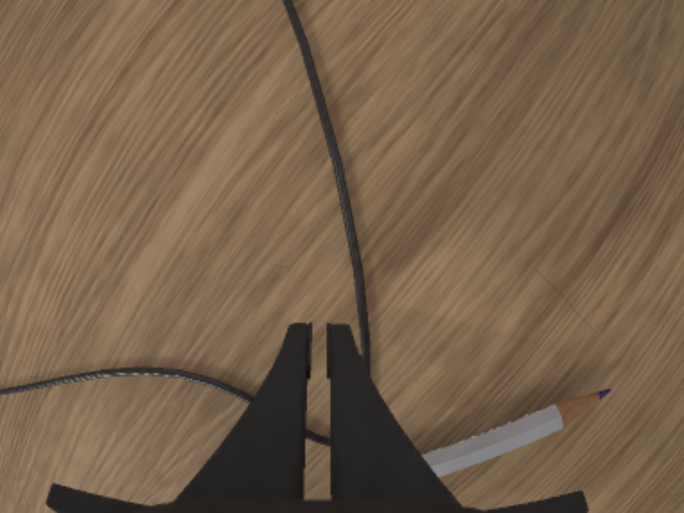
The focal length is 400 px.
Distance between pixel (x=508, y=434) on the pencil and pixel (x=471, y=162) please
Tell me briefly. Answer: Close to 9.1 cm.
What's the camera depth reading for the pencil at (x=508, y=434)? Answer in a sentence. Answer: It's 11.9 cm away.
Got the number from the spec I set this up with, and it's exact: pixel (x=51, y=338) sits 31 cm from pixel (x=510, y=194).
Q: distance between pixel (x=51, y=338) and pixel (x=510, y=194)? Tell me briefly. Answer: Straight line: 31 cm.
